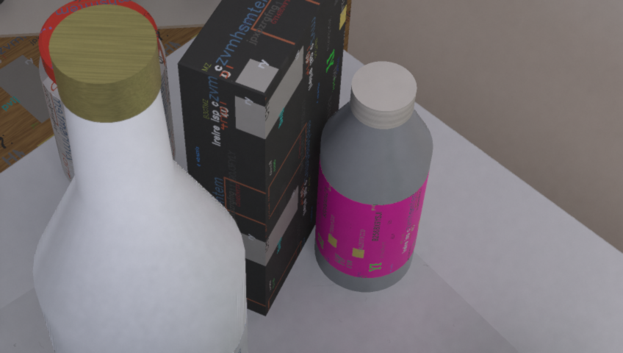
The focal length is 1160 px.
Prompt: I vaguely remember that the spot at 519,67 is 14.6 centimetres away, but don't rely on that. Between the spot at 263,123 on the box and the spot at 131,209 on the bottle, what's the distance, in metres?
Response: approximately 0.129 m

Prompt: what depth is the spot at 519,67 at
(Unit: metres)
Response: approximately 0.789 m

